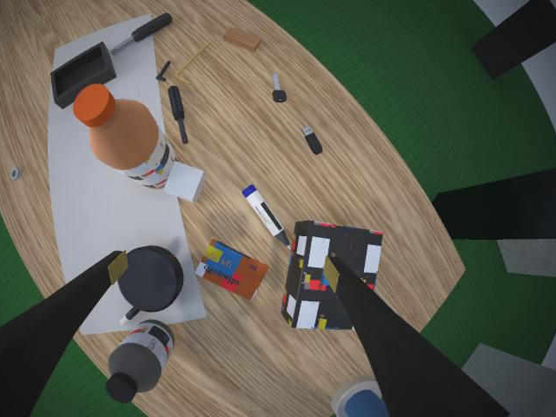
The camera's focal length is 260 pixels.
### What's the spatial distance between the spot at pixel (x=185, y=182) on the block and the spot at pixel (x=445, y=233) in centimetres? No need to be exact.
about 45 cm

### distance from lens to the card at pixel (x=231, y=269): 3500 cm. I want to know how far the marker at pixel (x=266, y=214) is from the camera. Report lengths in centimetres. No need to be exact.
about 33 cm

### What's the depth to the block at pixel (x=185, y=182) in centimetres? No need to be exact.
about 29 cm

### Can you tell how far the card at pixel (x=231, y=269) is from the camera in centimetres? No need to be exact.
3500 cm can't be right. It looks like about 33 cm.

